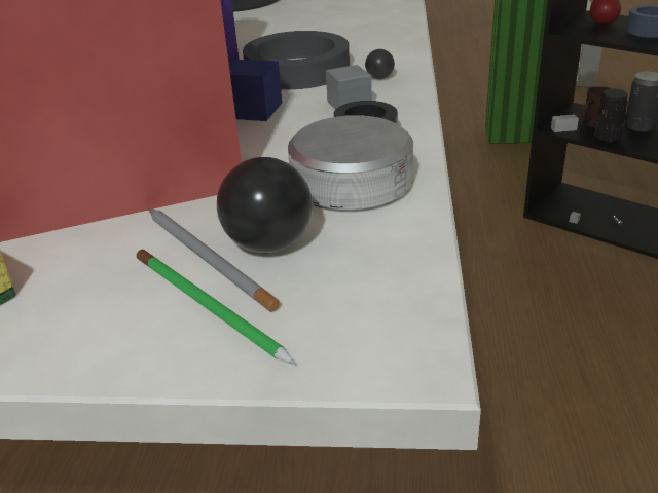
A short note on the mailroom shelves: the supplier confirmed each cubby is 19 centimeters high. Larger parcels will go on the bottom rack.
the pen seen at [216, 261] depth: 41.7 centimeters
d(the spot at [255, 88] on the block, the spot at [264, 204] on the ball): 21.9 centimeters
